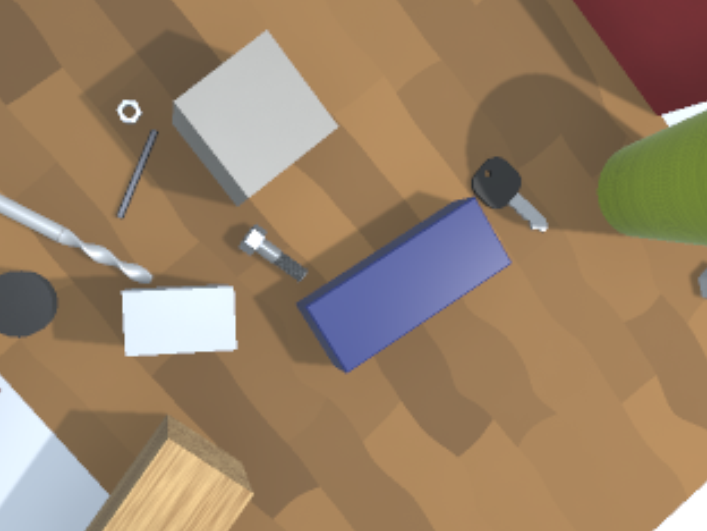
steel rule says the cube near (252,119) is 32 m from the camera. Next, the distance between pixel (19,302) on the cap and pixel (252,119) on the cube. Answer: 13.2 cm
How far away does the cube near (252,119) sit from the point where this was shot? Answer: Roughly 31.8 cm. The 32 m figure must have the wrong number or unit.
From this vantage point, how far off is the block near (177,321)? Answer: 31.9 cm
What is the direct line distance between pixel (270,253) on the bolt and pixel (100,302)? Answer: 8.4 cm
